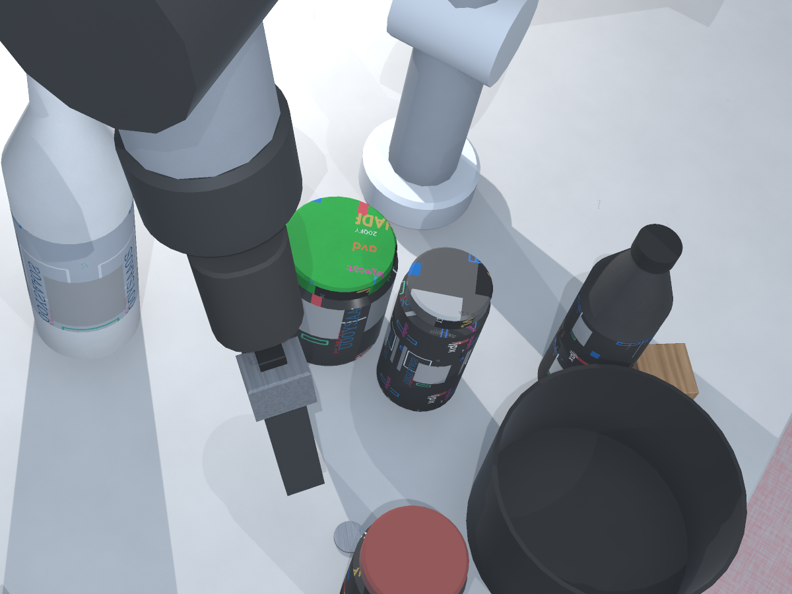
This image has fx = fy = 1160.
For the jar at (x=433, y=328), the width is 6 centimeters.
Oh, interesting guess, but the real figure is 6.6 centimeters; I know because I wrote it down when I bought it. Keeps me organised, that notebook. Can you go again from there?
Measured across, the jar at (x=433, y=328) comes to 6.6 centimeters.
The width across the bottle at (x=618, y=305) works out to 6.4 centimeters.
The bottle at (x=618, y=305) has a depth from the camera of 84 centimeters.
